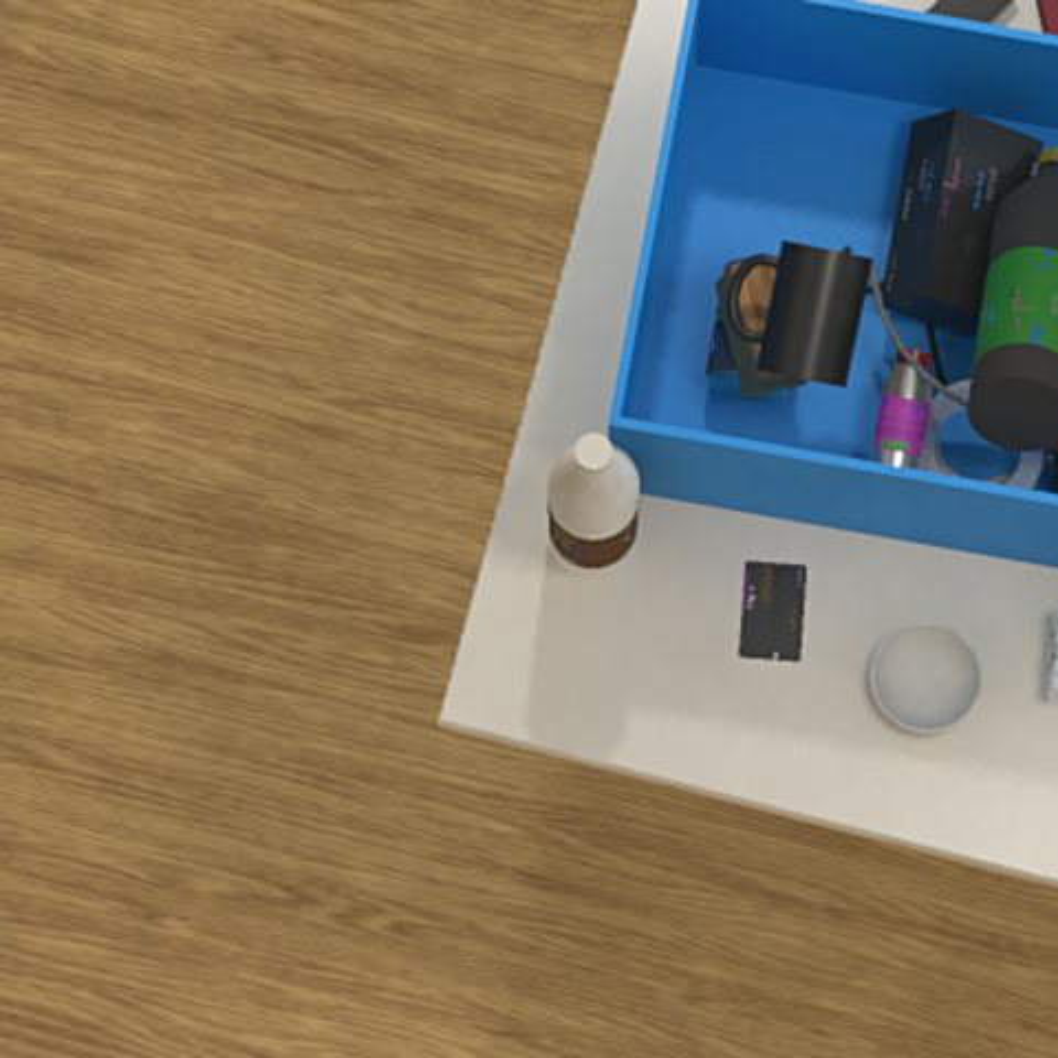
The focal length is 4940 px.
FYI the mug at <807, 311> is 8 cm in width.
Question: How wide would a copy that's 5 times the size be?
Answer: It works out to 40 cm.

